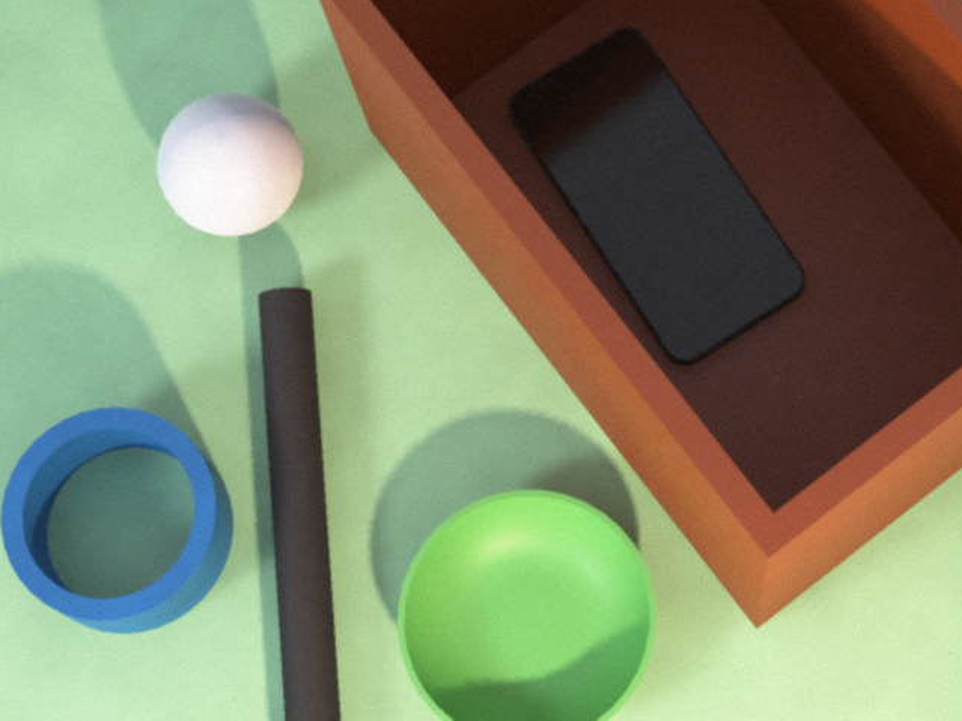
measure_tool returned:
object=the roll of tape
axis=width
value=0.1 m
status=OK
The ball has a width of 0.06 m.
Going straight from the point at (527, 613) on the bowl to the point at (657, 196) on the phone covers 0.2 m.
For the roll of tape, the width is 0.1 m.
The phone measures 0.07 m across.
